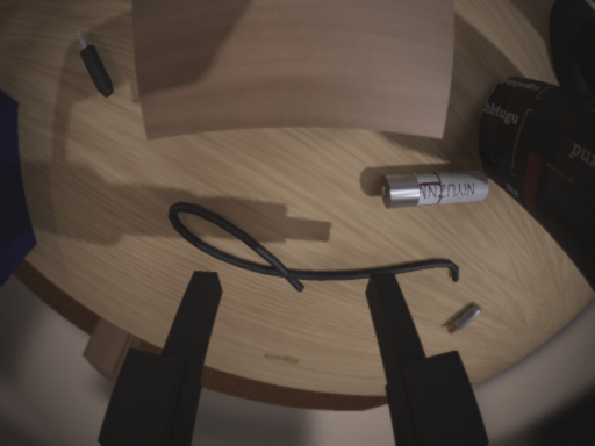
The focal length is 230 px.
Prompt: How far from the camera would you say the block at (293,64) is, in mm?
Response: ~41 mm.

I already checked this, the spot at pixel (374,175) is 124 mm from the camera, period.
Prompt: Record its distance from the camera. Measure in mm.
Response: 124 mm.

